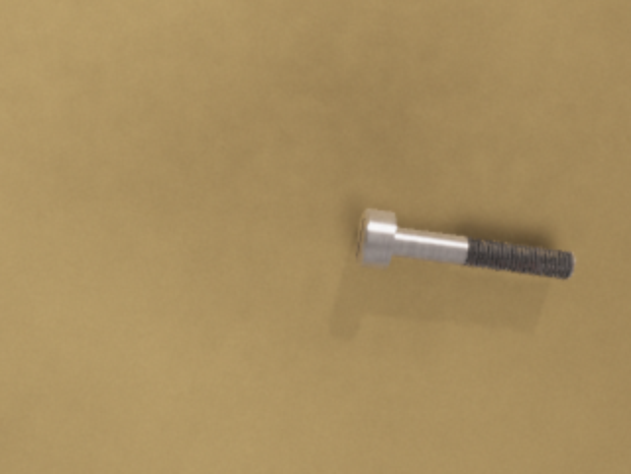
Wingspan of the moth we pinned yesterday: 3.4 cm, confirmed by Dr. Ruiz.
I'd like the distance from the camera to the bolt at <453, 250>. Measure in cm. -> 20.3 cm
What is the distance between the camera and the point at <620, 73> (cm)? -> 20.4 cm
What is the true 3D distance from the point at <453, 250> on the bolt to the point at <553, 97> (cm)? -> 4.7 cm
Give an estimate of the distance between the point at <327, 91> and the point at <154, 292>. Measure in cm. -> 7.1 cm
